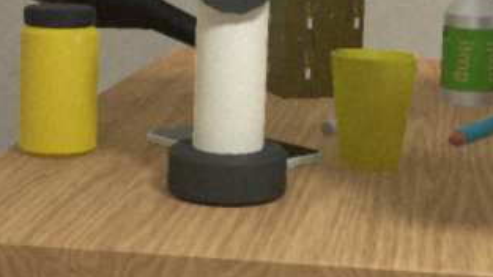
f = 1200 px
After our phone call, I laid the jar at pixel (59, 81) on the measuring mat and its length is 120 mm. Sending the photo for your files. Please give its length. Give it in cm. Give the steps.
Actual size ≈ 12.0 cm (your figure)
Answer: 12.0 cm
